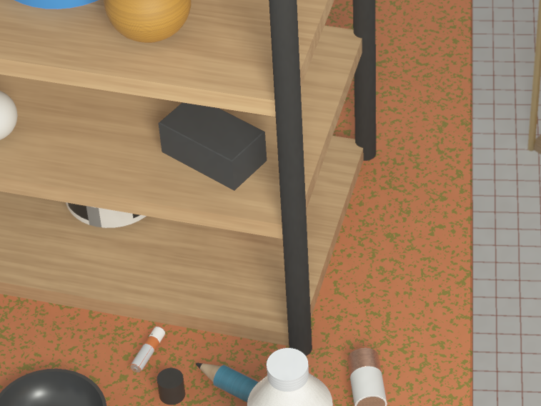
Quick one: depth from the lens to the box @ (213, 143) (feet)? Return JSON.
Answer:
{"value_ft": 4.8}
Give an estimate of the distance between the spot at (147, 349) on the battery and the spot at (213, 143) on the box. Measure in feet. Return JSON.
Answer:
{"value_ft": 0.6}
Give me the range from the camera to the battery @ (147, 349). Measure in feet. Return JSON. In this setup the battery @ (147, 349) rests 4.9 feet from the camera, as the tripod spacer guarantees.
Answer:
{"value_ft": 4.9}
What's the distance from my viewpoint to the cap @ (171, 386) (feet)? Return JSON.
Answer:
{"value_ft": 4.8}
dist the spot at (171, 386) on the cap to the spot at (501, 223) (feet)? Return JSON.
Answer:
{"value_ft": 4.6}
